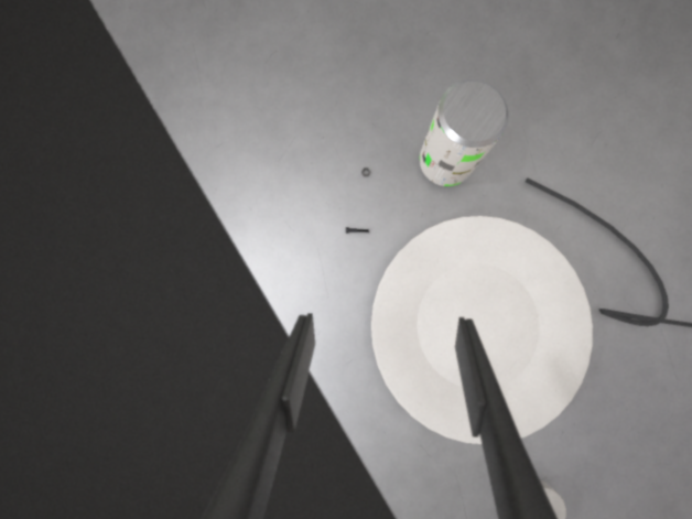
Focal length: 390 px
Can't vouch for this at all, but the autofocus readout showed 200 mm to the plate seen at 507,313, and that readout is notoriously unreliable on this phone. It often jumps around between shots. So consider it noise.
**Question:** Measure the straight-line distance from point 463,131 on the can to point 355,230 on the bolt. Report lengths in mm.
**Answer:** The distance is about 166 mm.

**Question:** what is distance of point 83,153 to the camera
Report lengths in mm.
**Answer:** About 1462 mm from the camera.

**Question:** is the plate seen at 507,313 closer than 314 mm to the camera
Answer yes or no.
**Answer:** No

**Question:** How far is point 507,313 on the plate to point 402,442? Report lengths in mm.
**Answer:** Close to 186 mm.

